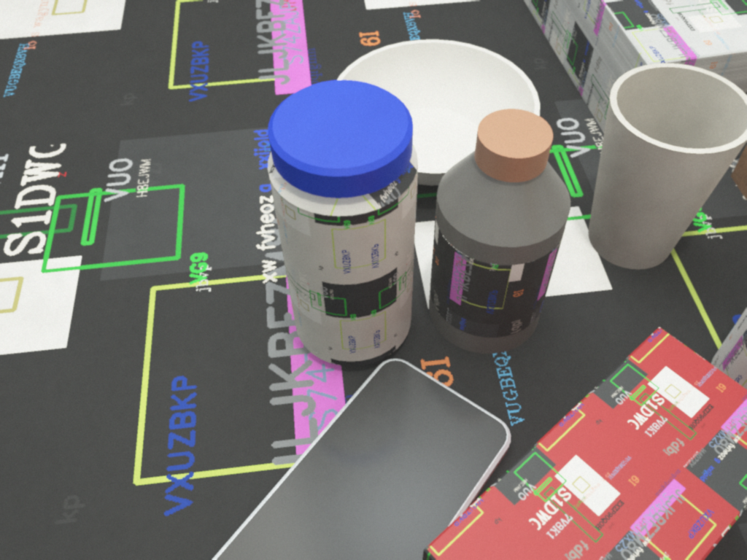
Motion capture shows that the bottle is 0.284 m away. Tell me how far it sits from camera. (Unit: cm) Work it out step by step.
Distance ≈ 28.4 cm (from the question)
No estimate is needed, so the answer is 28.4 cm.
